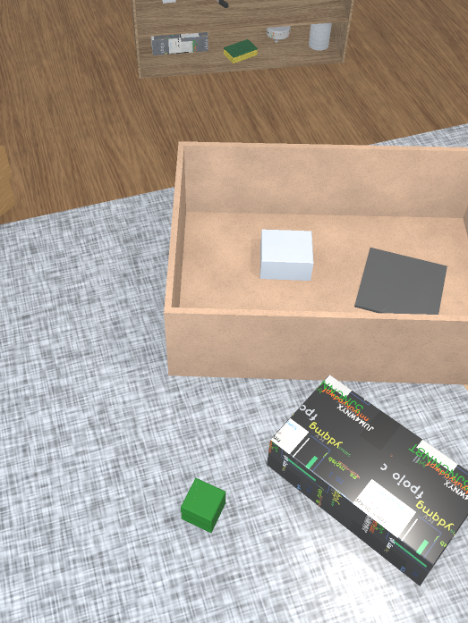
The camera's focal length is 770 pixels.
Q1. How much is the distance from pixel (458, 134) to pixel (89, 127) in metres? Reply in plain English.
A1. I get 1.555m.

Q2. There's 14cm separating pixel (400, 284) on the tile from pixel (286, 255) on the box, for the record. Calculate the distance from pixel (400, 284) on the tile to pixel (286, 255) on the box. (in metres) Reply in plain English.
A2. 0.14m

